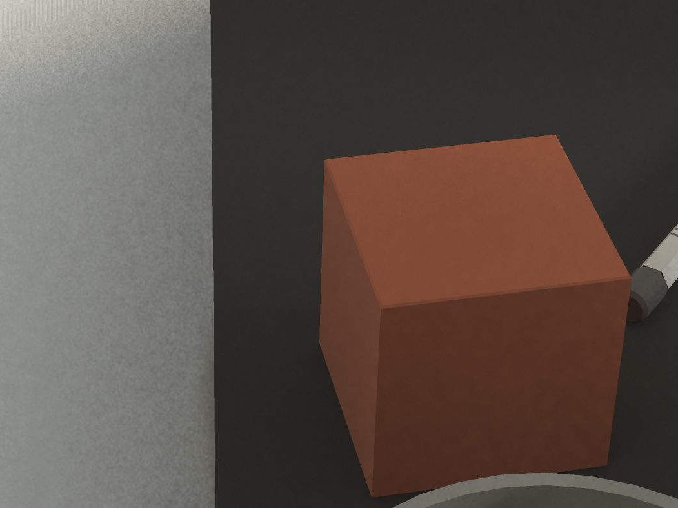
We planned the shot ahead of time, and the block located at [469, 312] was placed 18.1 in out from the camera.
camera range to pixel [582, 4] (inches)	25.7
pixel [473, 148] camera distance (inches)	19.7
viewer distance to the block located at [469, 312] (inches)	18.1
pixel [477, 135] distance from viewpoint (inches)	23.5
